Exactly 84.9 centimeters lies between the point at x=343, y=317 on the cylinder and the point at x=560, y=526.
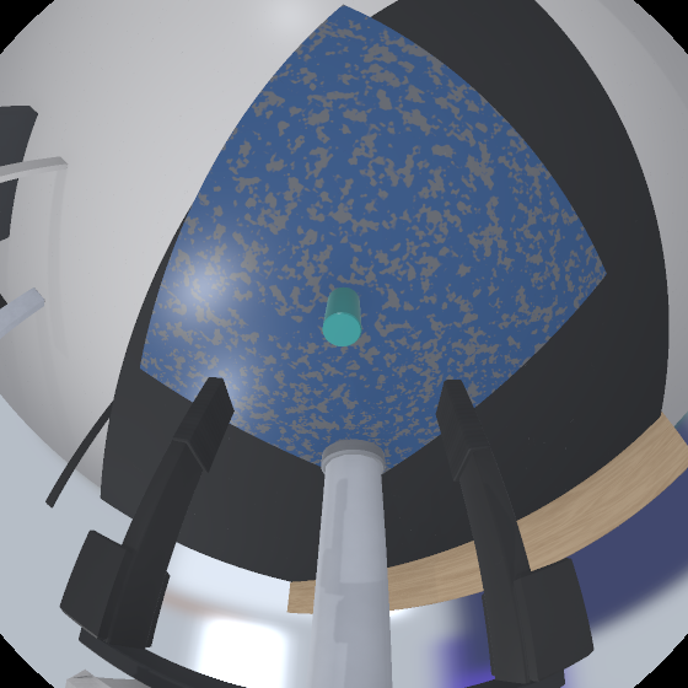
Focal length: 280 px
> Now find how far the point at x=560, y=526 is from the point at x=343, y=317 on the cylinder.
84.9 centimeters
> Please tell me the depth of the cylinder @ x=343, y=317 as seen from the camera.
21.3 centimeters
